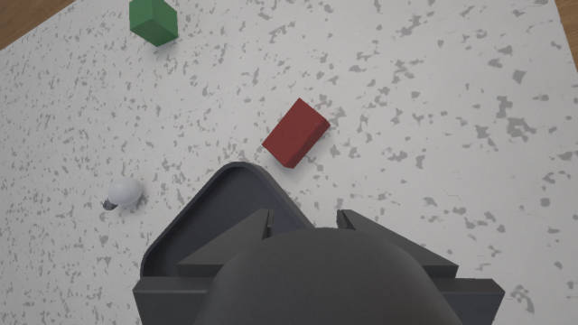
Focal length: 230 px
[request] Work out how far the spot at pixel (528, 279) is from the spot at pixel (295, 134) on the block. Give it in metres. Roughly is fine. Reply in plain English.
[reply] Around 0.17 m, point to point.
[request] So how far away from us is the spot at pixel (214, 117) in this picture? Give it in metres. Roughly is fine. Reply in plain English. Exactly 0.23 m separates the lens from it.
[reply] The depth is 0.23 m.
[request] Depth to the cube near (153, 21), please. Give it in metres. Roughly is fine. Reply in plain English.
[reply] Depth: 0.23 m.
